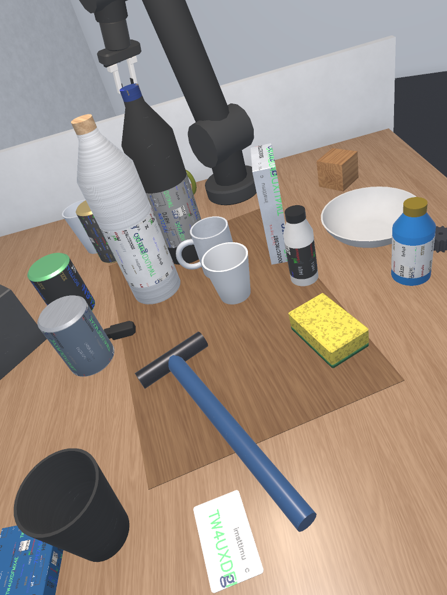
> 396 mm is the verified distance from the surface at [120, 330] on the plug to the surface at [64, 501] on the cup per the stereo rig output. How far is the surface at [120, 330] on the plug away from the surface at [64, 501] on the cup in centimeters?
39.6 cm.
